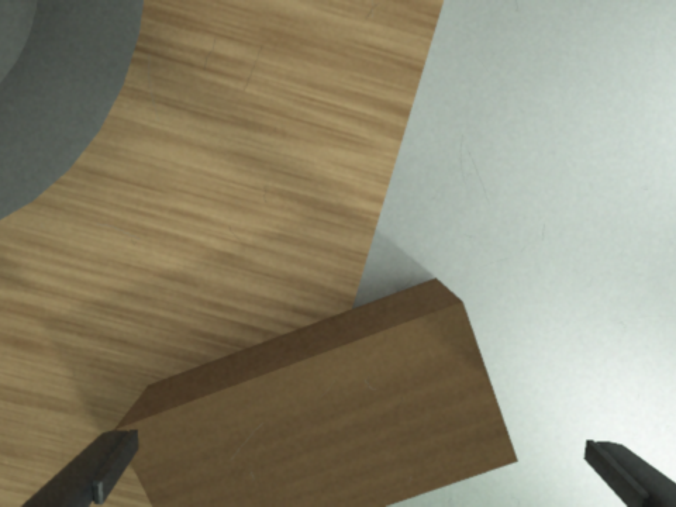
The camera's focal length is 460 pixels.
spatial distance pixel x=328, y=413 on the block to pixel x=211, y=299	1.8 inches
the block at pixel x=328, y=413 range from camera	4.5 inches
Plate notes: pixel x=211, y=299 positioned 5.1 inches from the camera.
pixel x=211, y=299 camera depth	5.1 inches
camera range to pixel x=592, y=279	5.3 inches
